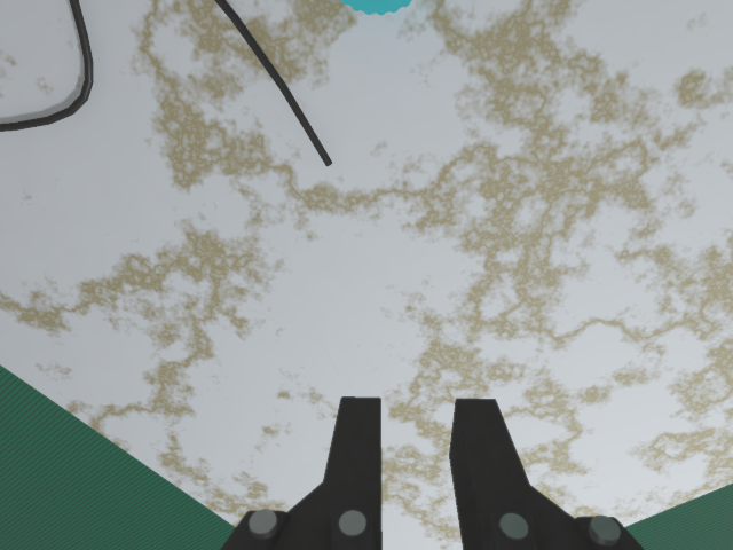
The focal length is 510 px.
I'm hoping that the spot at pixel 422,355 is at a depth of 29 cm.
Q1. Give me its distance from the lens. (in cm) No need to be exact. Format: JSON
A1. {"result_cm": 37}

